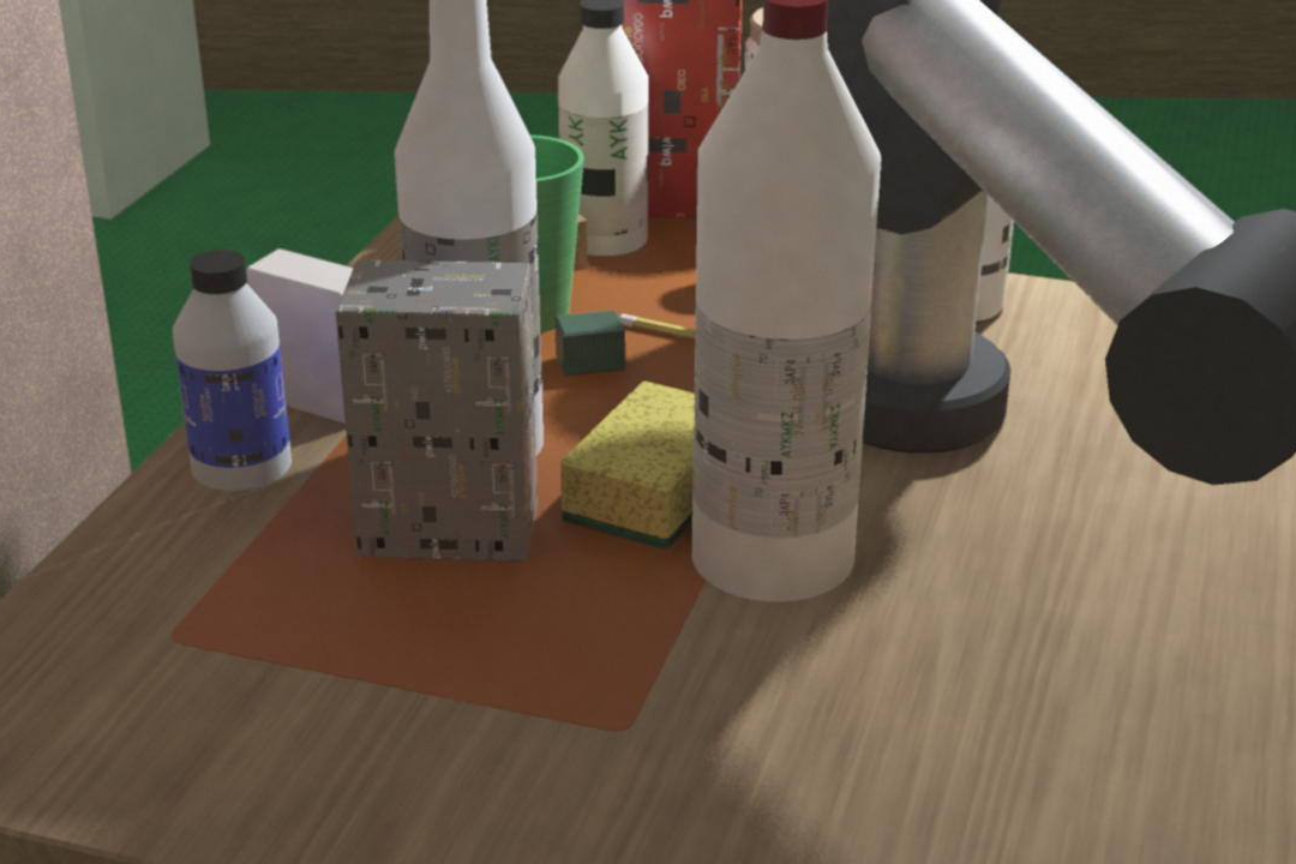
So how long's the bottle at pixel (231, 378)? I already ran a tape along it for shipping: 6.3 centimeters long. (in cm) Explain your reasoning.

Real size: about 6.3 cm, as given
Answer: 6.3 cm
